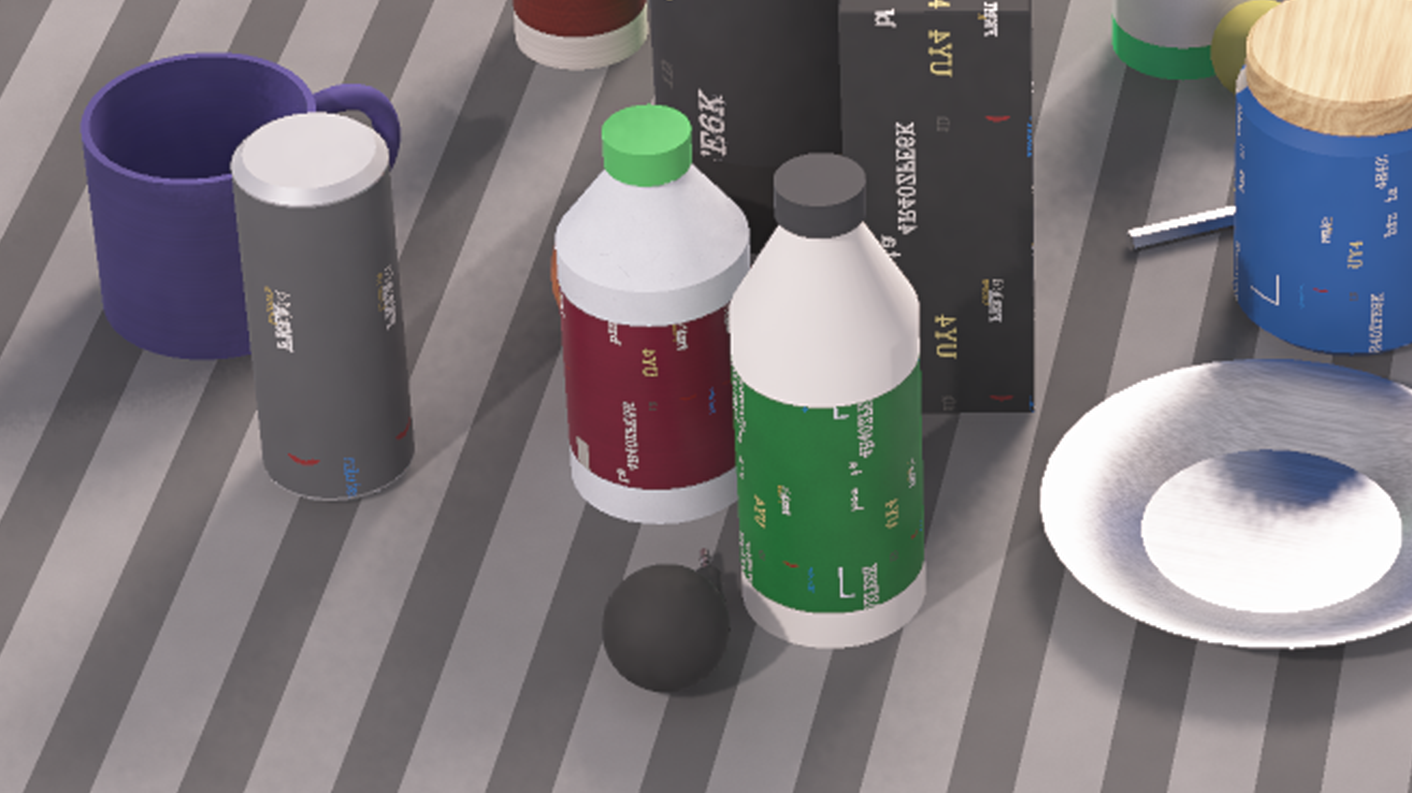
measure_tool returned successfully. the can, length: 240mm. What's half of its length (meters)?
0.12
